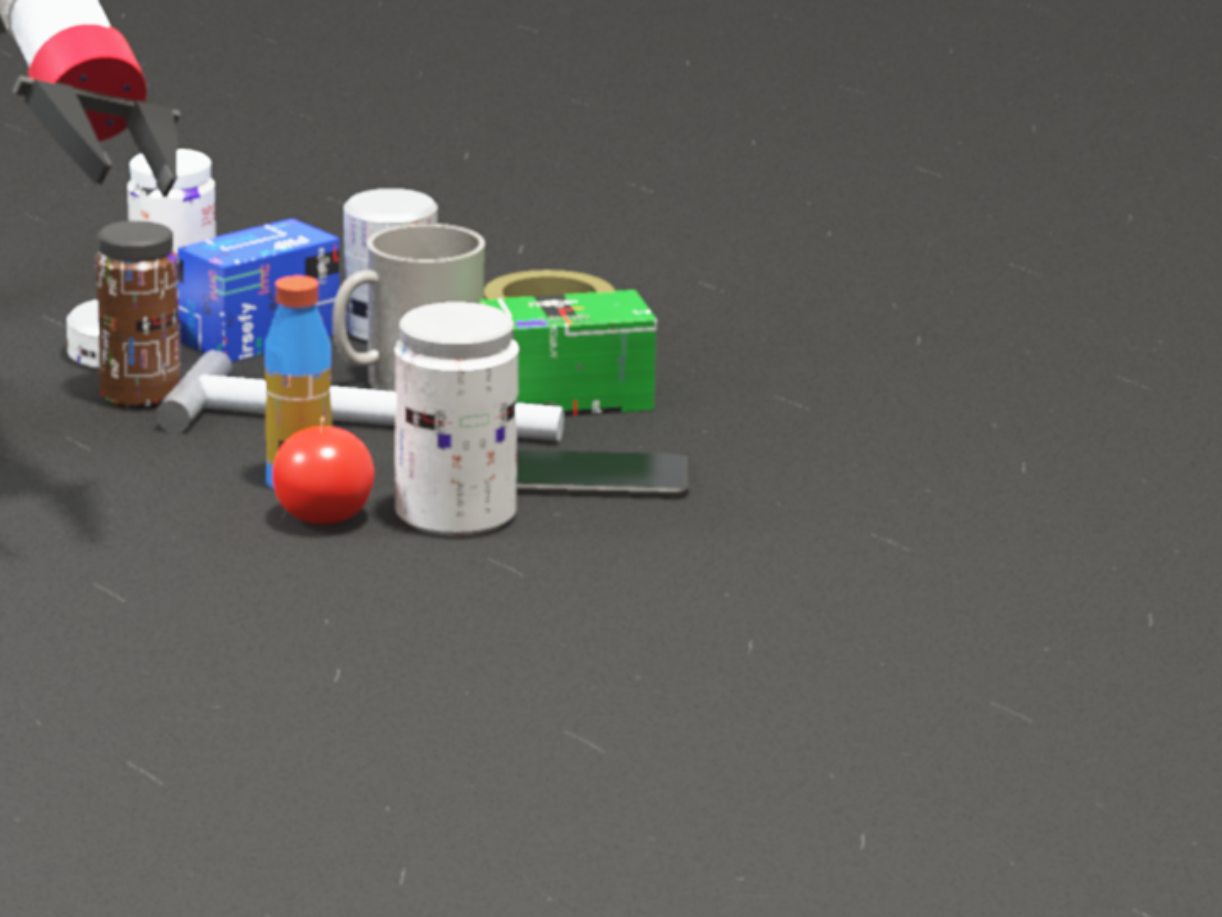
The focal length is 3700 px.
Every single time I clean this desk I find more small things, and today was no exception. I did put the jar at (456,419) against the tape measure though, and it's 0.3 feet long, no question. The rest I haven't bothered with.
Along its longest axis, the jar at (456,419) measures 0.3 feet.
